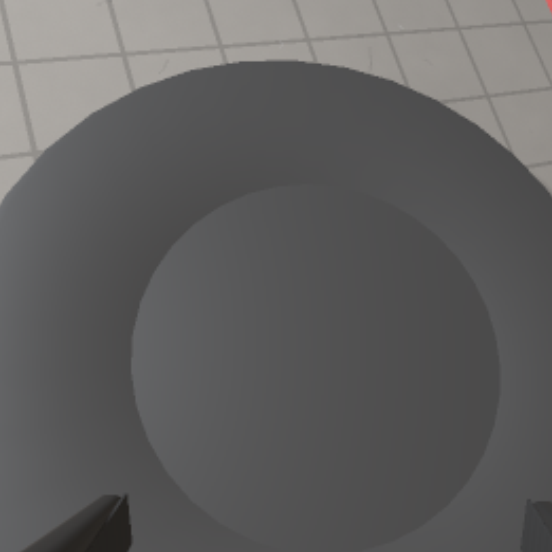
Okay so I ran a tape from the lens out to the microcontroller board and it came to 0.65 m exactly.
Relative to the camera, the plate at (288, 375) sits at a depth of 0.202 m.
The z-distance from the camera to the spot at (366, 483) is 0.189 m.
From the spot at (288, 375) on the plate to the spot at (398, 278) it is 0.066 m.
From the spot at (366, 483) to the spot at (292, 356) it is 0.057 m.
